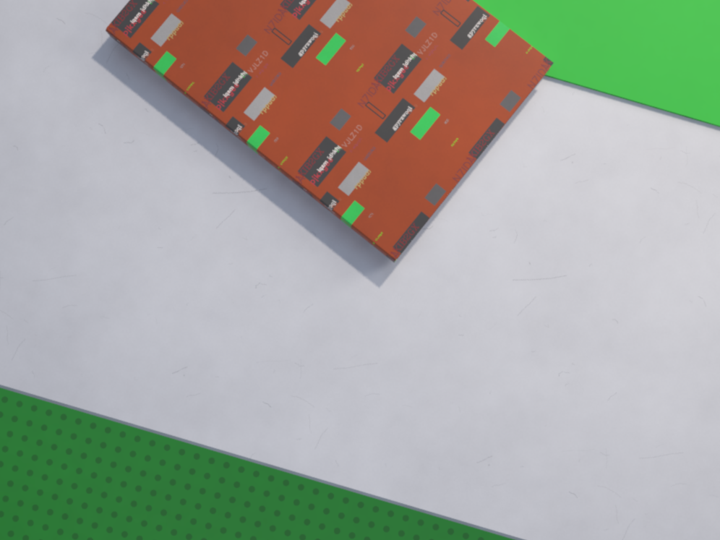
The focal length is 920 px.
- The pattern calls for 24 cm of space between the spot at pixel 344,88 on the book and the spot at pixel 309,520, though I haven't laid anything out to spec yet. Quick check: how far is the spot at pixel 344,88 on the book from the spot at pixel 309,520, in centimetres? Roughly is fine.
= 73
